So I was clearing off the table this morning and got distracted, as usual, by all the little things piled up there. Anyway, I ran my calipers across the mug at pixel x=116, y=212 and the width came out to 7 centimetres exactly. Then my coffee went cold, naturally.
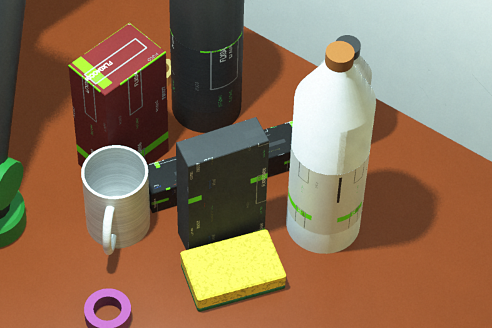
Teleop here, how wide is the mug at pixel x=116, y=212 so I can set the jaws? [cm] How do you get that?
Real span = 7.0 cm (from the question)
There's nothing to calculate: the width is 7.0 cm.
